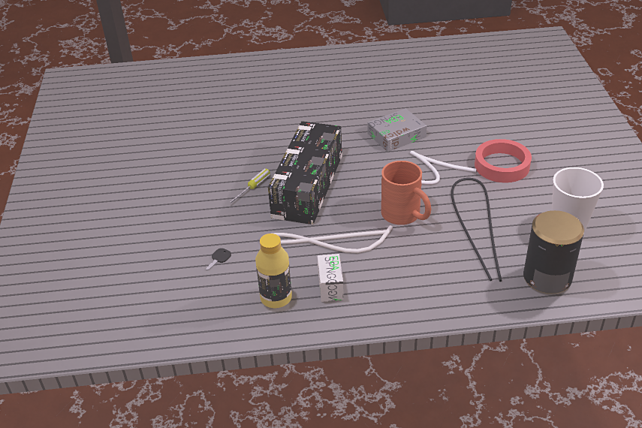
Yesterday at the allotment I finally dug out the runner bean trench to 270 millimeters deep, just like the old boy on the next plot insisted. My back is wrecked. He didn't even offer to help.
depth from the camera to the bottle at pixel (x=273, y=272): 1176 millimeters
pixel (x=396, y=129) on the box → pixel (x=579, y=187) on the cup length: 364 millimeters
